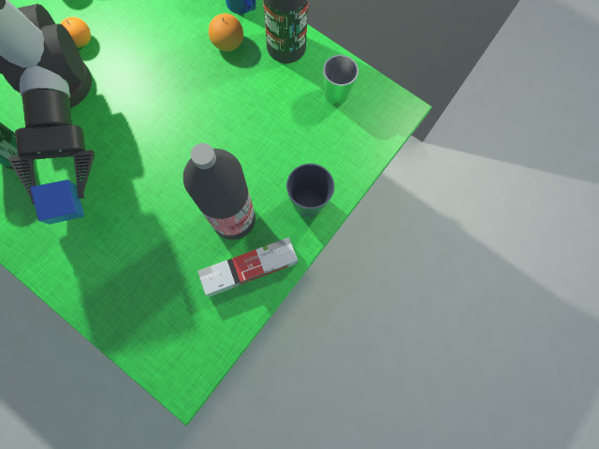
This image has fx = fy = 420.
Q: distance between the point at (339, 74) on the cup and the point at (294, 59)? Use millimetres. 114 millimetres.
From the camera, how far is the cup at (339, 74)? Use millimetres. 890 millimetres.
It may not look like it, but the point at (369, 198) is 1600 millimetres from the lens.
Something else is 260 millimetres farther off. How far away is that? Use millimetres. 1860 millimetres.
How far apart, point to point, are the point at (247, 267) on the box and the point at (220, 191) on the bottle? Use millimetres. 221 millimetres.
